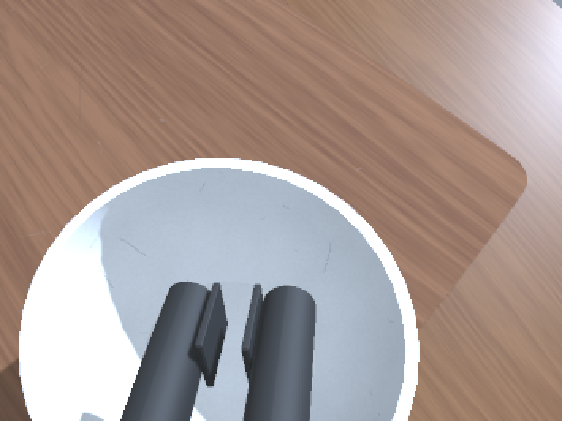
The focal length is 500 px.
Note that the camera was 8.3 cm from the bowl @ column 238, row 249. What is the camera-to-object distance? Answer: 8.3 cm.
